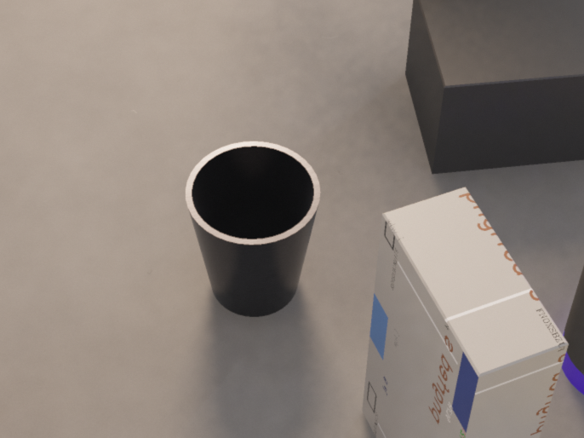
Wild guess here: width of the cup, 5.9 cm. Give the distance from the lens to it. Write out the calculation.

Actual size ≈ 6.2 cm
Endpoints: (189, 212), (308, 242)
Size in the image = √((308 − 189)² + (242 − 212)²) = 123 px
Focal length ≈ 1290 px
Distance from the camera = focal length × actual size / size in the image = 1290 × 6.2 / 123 = 65.0 cm
